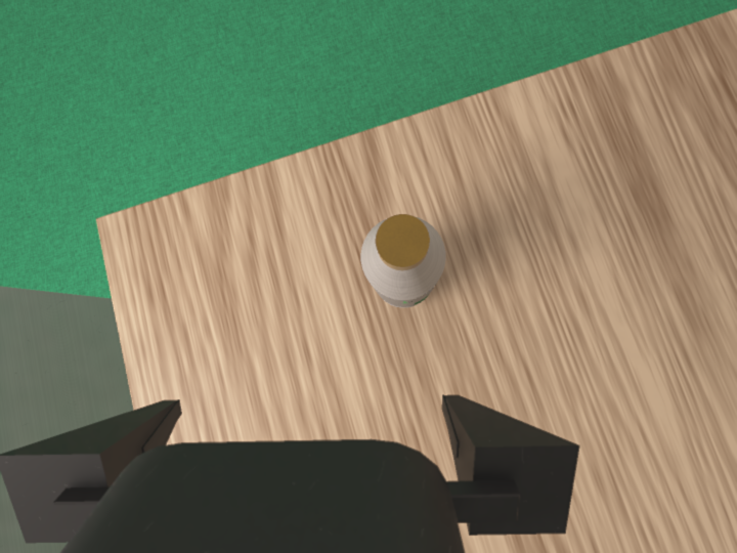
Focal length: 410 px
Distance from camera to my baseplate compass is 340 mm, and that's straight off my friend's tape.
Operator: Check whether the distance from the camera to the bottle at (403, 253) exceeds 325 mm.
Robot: No.
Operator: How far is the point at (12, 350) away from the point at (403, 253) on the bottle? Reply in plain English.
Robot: The direct distance between the point at (403, 253) on the bottle and the point at (12, 350) works out to 584 mm.
